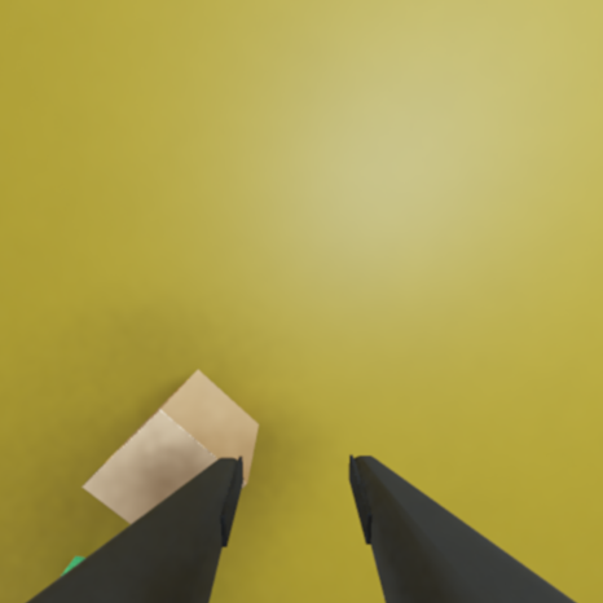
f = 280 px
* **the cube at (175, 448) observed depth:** 123 mm
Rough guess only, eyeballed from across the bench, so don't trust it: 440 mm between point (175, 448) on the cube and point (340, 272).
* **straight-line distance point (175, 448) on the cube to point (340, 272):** 129 mm
